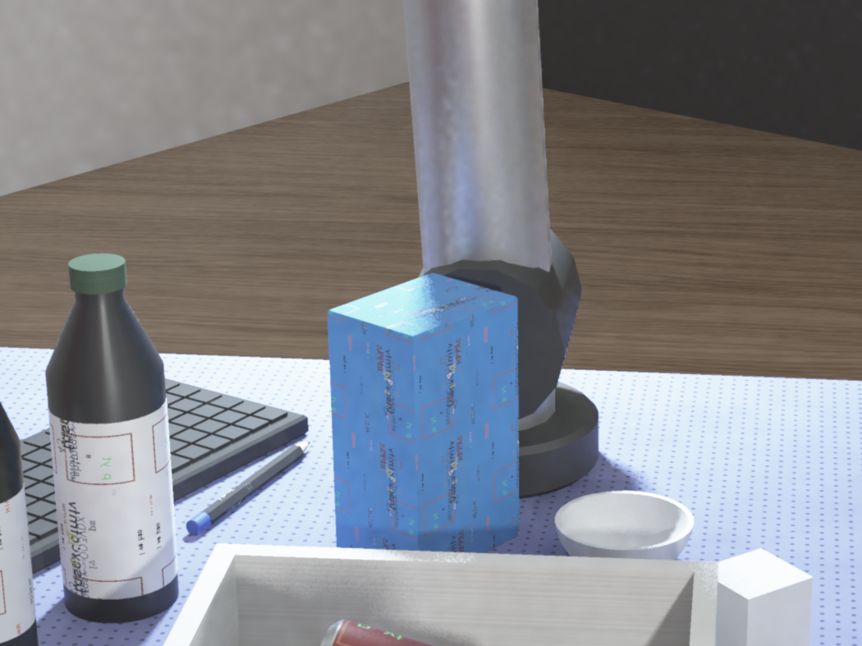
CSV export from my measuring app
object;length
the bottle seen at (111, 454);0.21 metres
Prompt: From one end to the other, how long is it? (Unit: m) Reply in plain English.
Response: 0.21 metres end to end.

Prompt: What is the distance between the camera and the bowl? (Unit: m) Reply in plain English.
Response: It's 1.36 metres away.

